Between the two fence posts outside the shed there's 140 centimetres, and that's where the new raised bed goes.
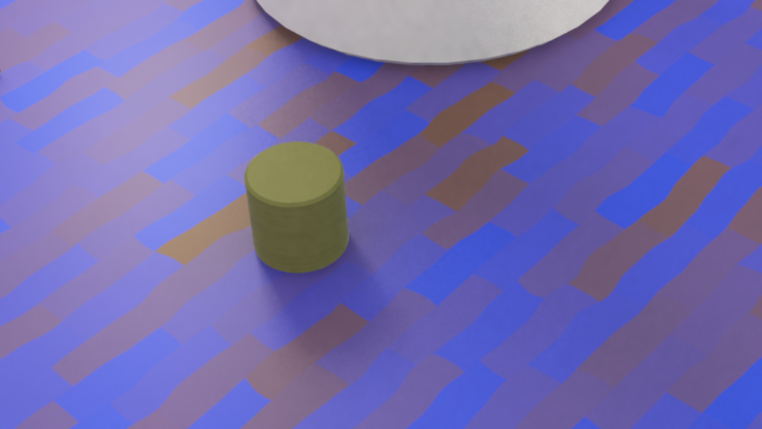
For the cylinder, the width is 2.7 centimetres.
